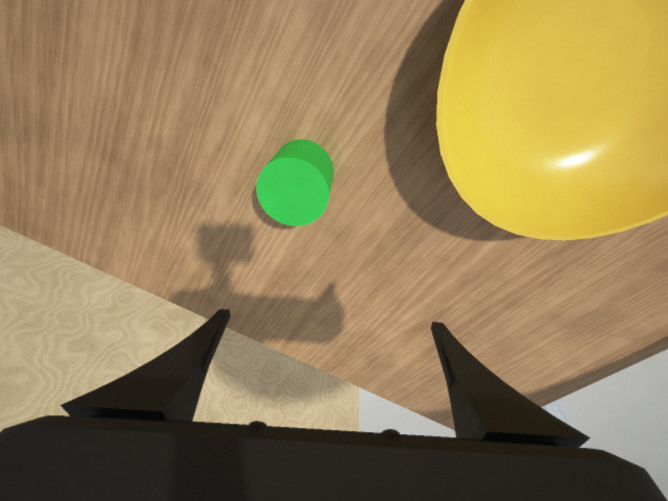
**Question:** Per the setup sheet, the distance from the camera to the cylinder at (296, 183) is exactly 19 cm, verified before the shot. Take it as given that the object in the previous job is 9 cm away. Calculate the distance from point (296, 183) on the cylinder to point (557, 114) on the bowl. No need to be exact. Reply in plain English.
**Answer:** Straight-line distance, point (296, 183) on the cylinder to point (557, 114) on the bowl: 18 cm.

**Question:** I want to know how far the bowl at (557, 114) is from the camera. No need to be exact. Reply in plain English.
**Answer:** The camera sees the bowl at (557, 114) at a depth of 19 cm.

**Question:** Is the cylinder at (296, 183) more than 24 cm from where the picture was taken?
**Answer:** Nope

